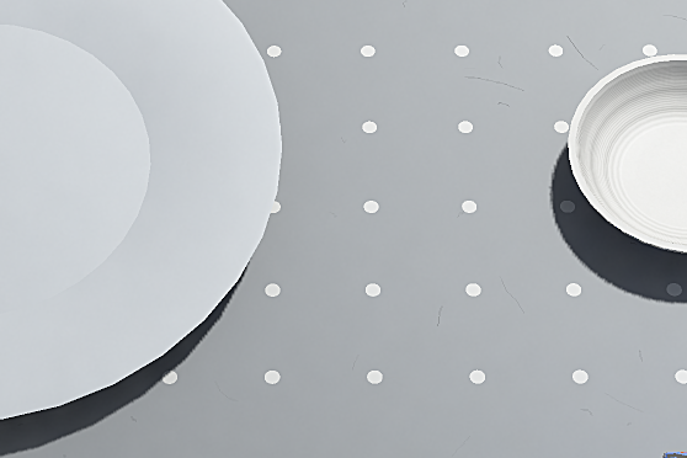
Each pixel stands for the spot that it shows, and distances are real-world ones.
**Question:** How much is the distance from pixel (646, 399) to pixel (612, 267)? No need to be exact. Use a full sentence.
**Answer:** Taking depth into account, pixel (646, 399) and pixel (612, 267) are 6cm apart.

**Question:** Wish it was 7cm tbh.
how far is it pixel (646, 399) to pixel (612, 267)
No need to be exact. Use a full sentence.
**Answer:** Taking depth into account, pixel (646, 399) and pixel (612, 267) are 6cm apart.

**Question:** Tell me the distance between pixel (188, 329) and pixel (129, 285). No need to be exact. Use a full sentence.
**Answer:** The segment joining pixel (188, 329) and pixel (129, 285) has a length of 4cm.

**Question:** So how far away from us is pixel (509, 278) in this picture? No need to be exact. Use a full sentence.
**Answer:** The distance from the camera to pixel (509, 278) is 107cm.

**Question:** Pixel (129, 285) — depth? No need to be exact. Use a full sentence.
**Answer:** Measured from the camera, pixel (129, 285) is 105cm away.

